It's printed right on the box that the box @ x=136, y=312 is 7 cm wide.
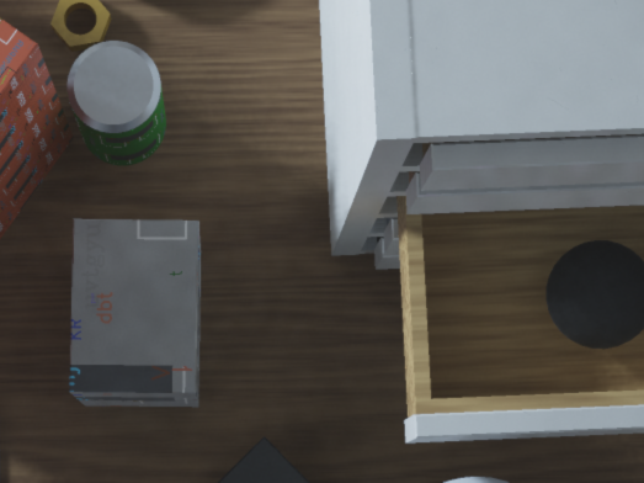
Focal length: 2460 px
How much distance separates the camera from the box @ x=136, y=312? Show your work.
Actual size = 7.0 cm (your figure)
Opposite edges: (71, 312), (199, 313)
Size in pixels = sqrt((199 - 71)^2 + (313 - 312)^2) = 128 px
Distance from the camera = focal length * actual size / size in pixels = 2460 * 7.0 / 128 = 134.5 cm
